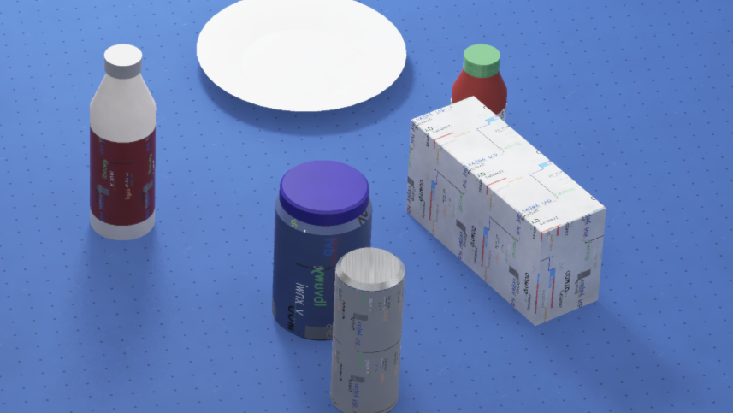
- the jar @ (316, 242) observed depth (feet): 10.7
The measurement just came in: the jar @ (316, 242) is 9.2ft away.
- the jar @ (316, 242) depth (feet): 9.2
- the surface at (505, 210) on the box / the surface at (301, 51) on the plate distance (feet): 1.1
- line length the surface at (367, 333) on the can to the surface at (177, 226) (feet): 0.8
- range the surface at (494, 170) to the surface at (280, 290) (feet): 0.6
